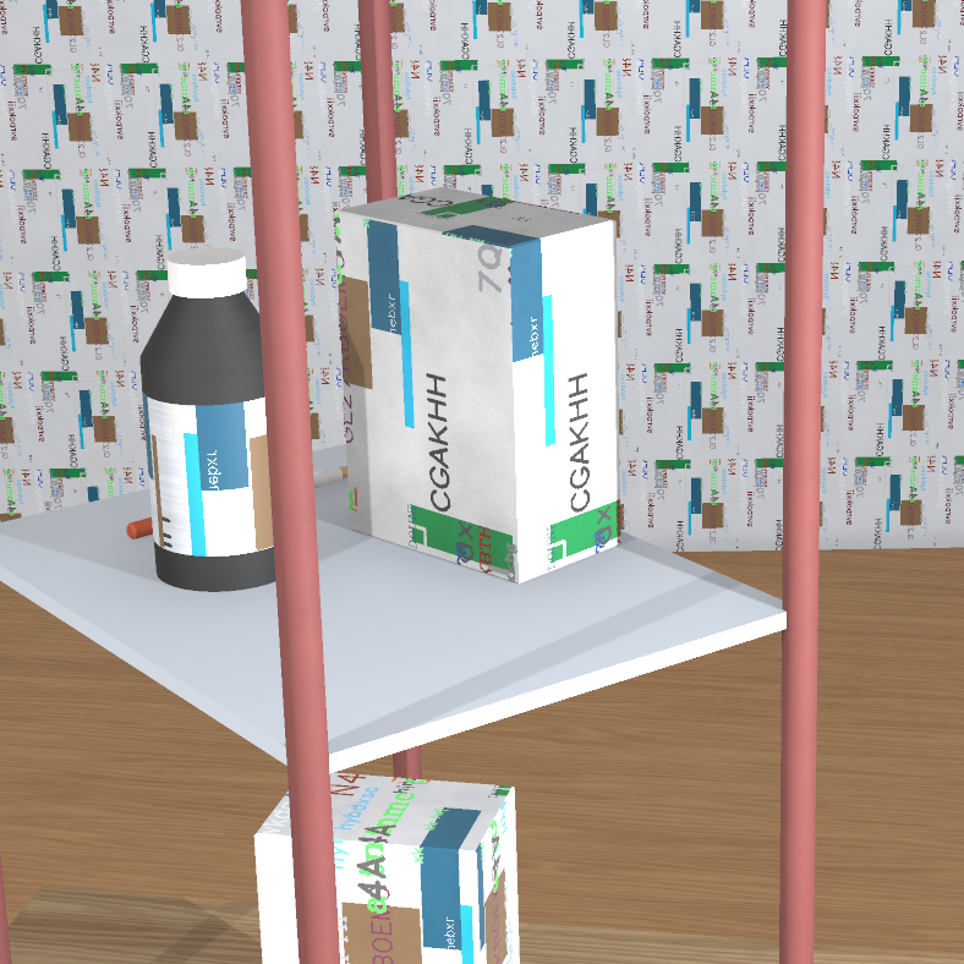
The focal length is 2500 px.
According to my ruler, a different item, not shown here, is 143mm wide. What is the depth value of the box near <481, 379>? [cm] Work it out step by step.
Real size ≈ 11.6 cm
Edges: (344, 388), (618, 382)
Size in pixels = √((618 − 344)² + (388 − 382)²) = 274 px
Depth = focal length × real size / size in pixels = 2500 × 11.6 / 274 = 105.8 cm
